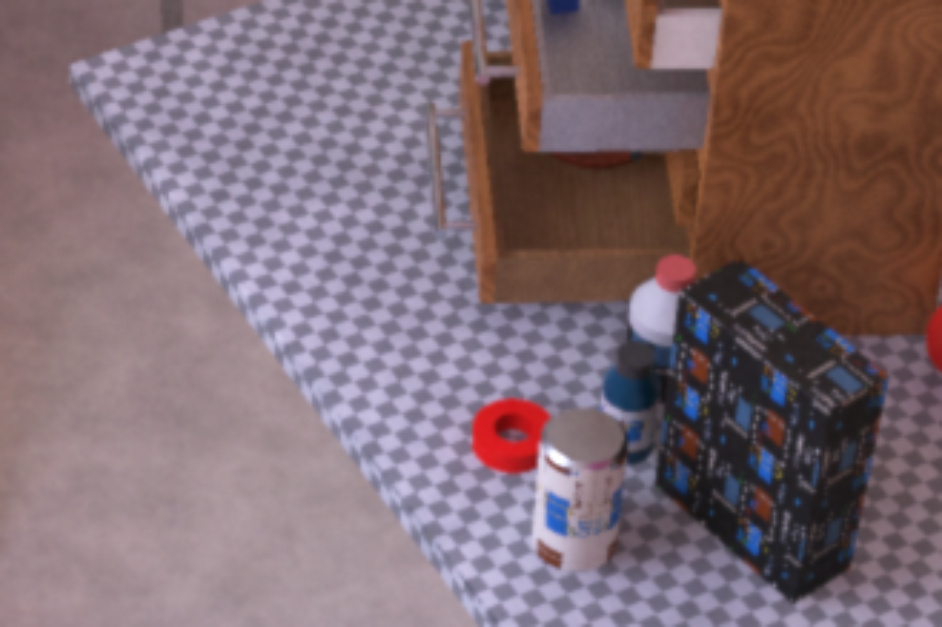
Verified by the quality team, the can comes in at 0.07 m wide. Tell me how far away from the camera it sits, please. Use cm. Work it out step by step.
Physical size: about 7.0 cm (from the question)
Opposite edges: (535, 484), (623, 495)
Apparent size = sqrt((623 - 535)^2 + (495 - 484)^2) = 89 px
Focal length: about 3060 px
Distance from the camera = focal length * physical size / apparent size = 3060 * 7.0 / 89 = 240.7 cm
